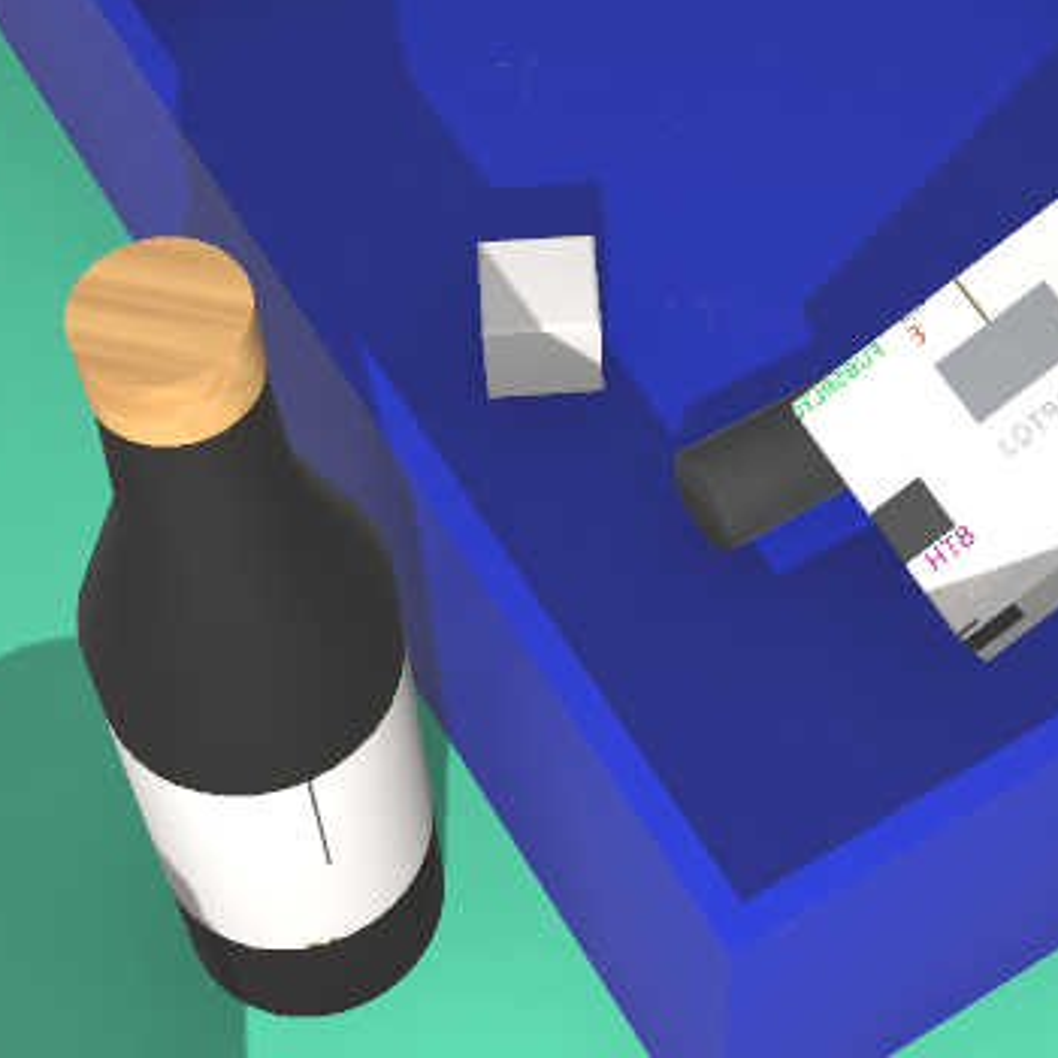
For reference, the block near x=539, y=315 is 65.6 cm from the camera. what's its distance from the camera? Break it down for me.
Depth = 65.6 cm (from the question)
So the depth is 65.6 cm.
